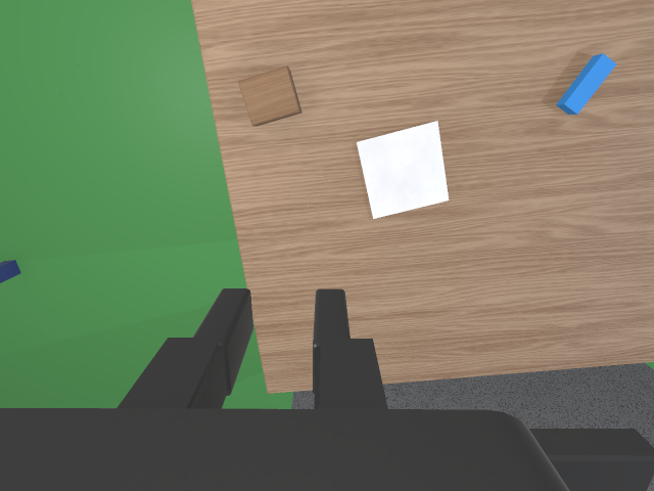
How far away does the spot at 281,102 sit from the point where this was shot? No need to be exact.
I'd say 0.35 meters.
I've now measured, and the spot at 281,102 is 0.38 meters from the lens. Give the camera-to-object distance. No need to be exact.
That's 0.38 meters.
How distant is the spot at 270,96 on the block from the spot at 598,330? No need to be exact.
I get 0.57 meters.
